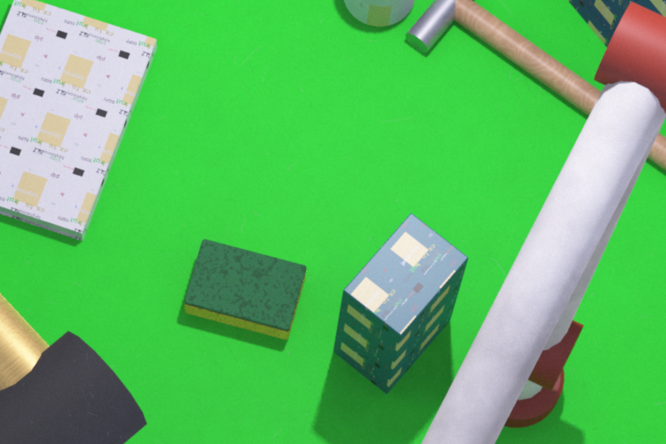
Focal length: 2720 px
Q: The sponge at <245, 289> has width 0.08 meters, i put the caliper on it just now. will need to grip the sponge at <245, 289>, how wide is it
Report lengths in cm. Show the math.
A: Physical span = 8.0 cm, as given
No estimate is needed, so the answer is 8.0 cm.
